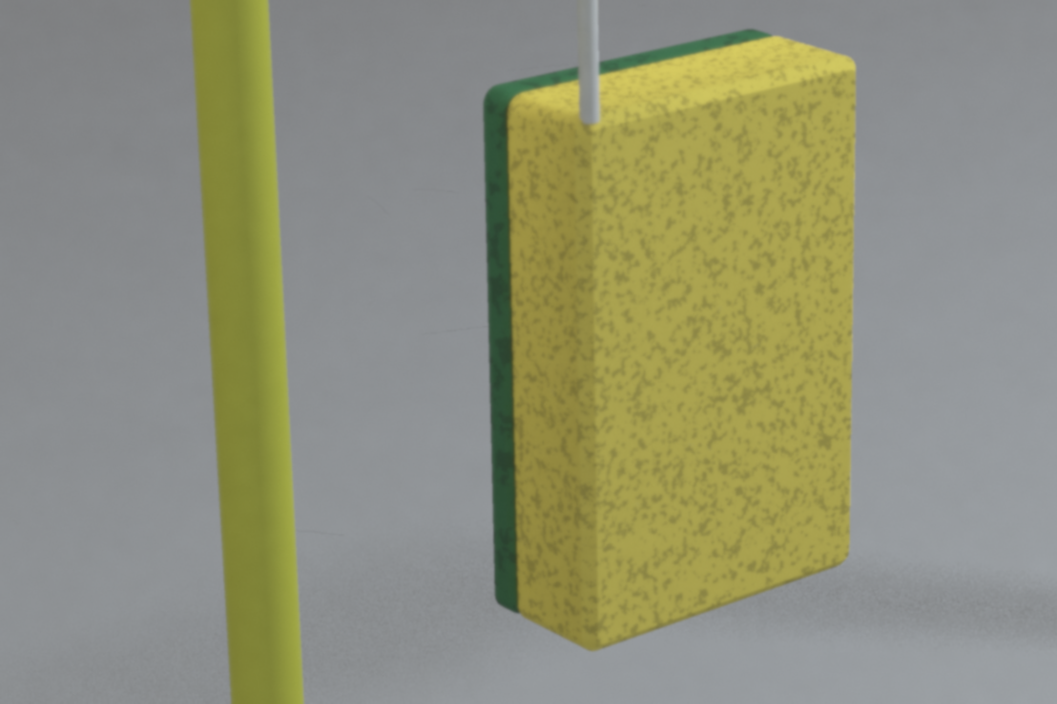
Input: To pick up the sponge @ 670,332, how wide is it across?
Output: Just about 6.7 cm.
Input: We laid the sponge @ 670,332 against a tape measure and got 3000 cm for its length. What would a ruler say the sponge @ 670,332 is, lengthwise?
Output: I think there's been a mix-up: it looks like 10.2 cm, not 3000 cm.
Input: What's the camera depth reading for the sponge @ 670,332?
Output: That's 60.3 cm.
